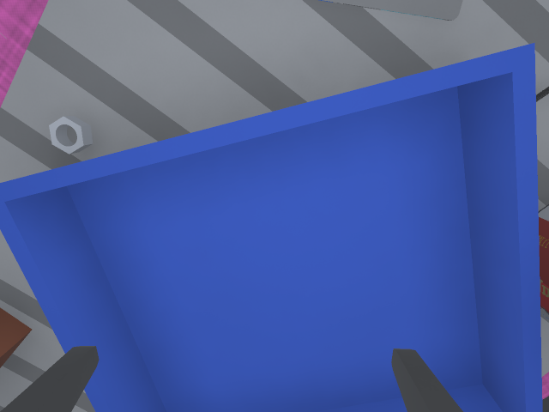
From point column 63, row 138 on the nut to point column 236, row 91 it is 9.2 centimetres.
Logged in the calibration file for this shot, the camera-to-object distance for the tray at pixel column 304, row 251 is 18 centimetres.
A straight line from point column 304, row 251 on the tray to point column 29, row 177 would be 13.2 centimetres long.
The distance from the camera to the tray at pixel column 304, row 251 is 18 centimetres.
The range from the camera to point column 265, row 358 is 20.2 centimetres.
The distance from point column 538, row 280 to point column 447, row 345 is 7.8 centimetres.
